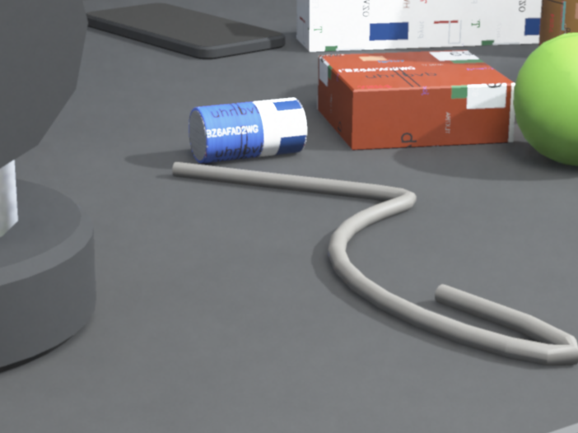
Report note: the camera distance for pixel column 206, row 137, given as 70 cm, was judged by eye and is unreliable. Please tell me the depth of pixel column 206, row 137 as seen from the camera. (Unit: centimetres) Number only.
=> 67.5
